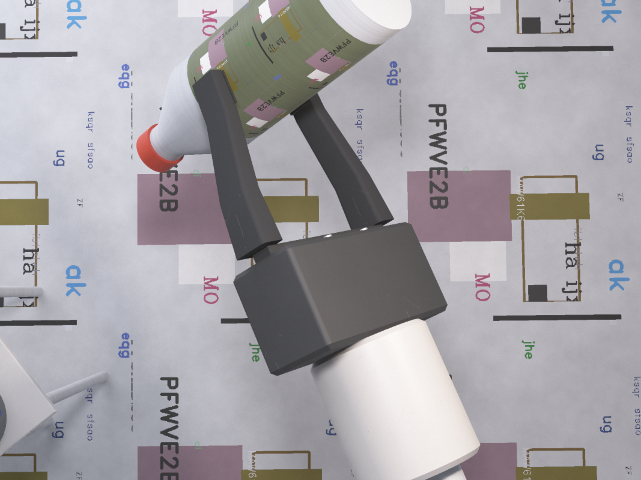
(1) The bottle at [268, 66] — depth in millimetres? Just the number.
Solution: 521
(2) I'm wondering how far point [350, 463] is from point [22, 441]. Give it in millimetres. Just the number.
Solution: 519
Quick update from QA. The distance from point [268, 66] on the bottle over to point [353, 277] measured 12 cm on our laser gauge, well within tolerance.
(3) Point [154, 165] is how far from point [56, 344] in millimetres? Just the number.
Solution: 363
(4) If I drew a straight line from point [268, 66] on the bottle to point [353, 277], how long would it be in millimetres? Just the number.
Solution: 120
